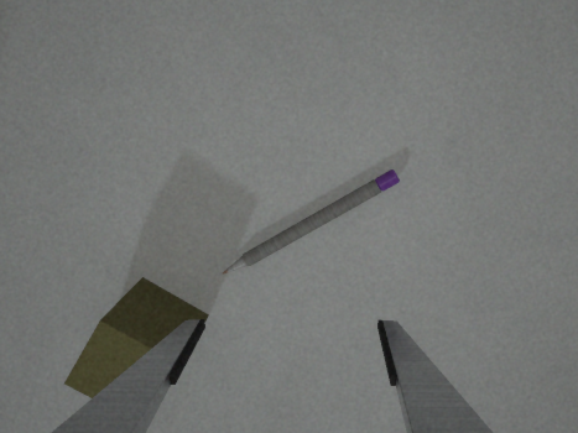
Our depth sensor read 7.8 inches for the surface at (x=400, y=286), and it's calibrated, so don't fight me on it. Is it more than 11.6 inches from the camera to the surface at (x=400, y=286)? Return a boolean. false
